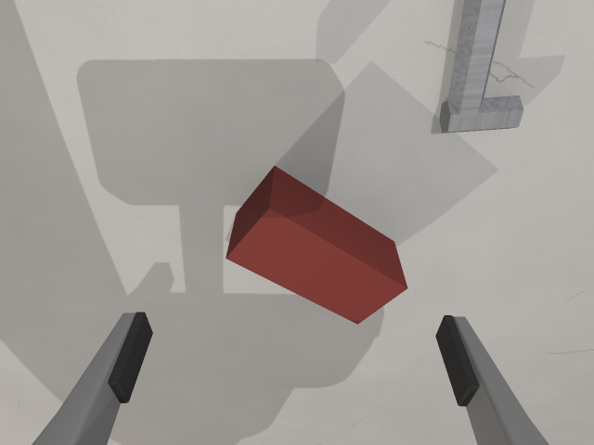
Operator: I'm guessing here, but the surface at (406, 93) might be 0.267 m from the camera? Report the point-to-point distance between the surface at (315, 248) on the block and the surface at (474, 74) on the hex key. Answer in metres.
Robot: Roughly 0.064 m.
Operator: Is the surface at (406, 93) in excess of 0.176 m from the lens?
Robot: No.
